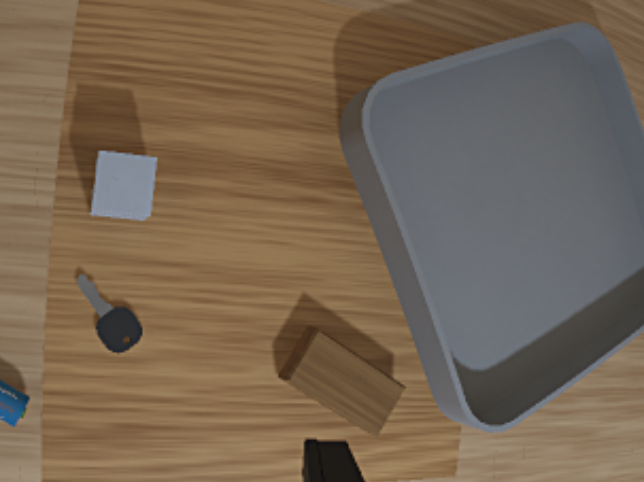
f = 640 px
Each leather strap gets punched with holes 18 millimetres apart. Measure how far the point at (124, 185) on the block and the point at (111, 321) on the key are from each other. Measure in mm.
approximately 74 millimetres
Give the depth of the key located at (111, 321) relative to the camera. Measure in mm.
approximately 321 millimetres
